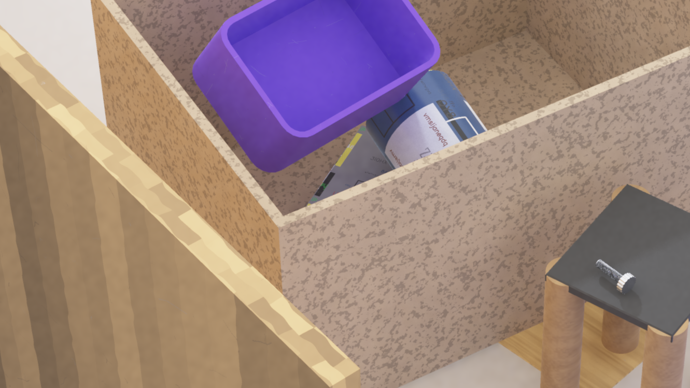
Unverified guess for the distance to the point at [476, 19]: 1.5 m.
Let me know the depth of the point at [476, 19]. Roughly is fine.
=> 2.1 m from the camera.
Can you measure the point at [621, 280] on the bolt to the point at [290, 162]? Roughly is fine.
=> About 0.3 m apart.
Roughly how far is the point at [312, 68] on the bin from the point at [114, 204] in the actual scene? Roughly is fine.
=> Straight line: 0.5 m.
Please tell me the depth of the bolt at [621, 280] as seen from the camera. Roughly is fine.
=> Roughly 1.7 m from the viewpoint.
